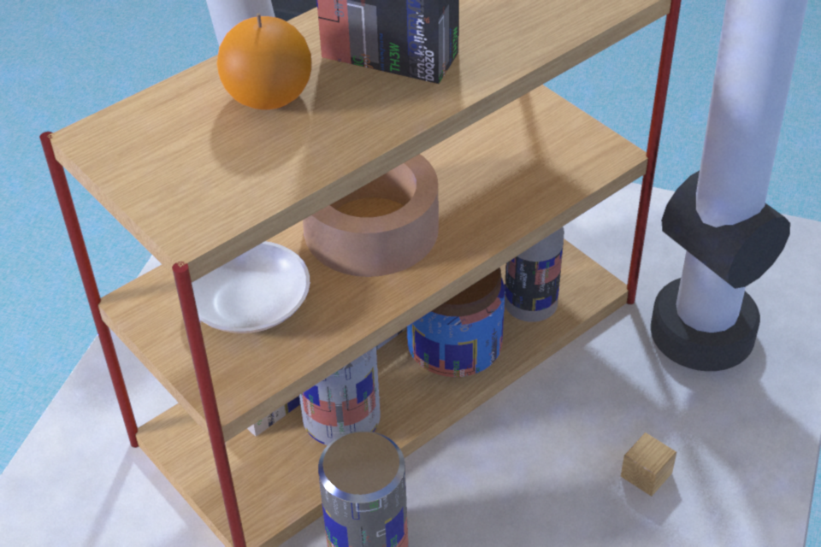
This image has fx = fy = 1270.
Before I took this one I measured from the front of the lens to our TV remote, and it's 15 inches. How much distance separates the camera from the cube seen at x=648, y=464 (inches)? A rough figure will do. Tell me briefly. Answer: Close to 42 inches.
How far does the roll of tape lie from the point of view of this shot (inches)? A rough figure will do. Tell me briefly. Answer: 39 inches, roughly.
